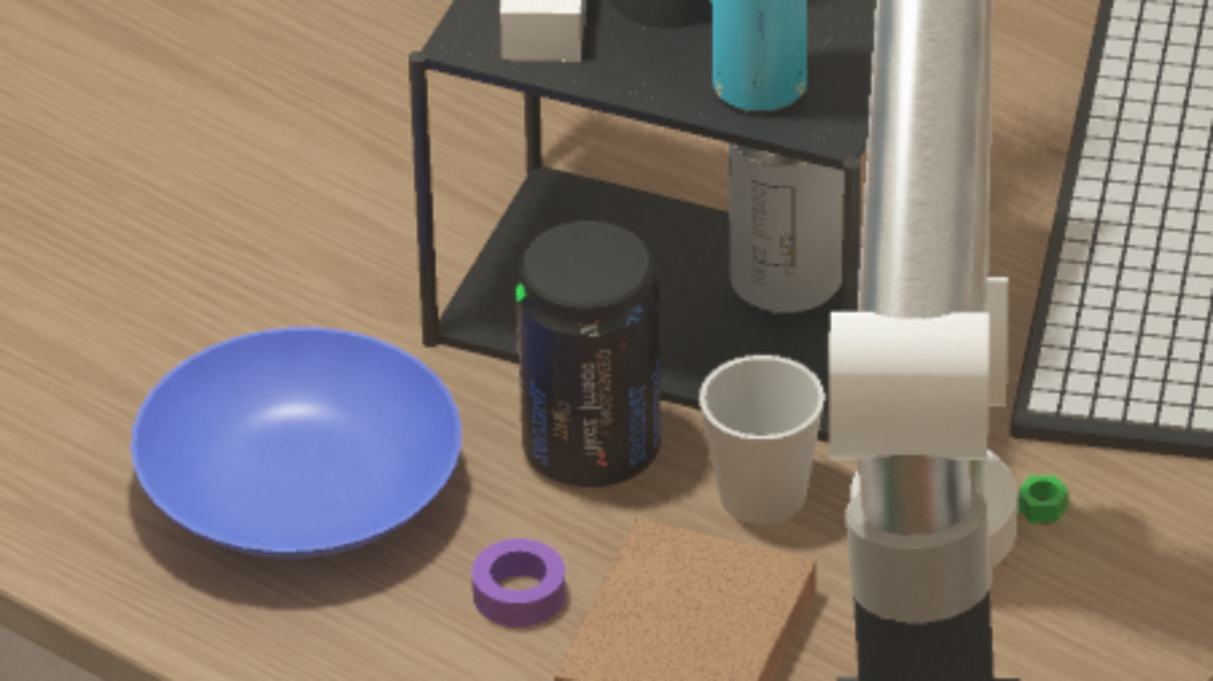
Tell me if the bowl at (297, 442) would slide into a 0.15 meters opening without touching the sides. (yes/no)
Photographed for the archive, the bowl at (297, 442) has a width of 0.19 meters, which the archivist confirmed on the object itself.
no
